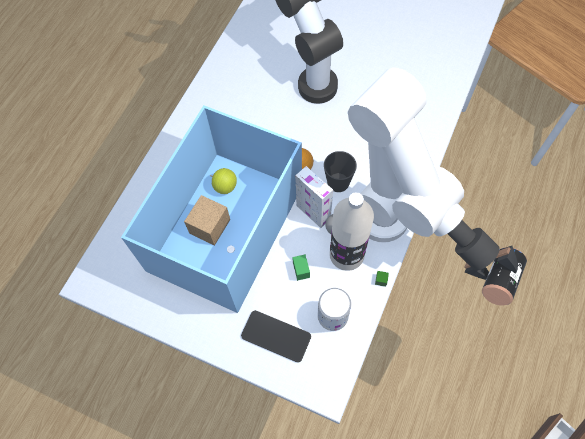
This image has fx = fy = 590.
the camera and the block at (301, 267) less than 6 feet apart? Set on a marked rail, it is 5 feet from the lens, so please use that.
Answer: Yep
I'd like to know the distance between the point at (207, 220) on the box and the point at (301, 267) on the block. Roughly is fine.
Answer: ~1 foot
